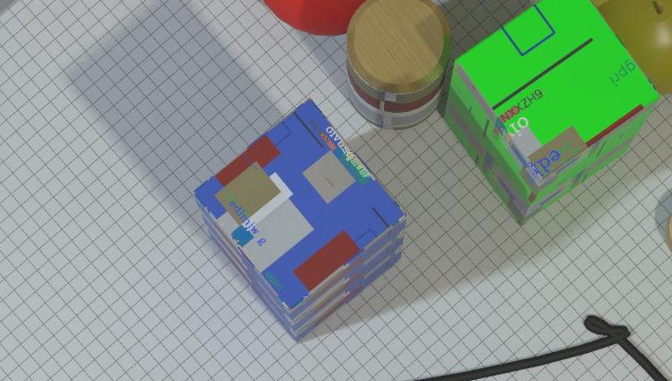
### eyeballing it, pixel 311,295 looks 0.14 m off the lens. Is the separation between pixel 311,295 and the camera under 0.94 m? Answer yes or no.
no

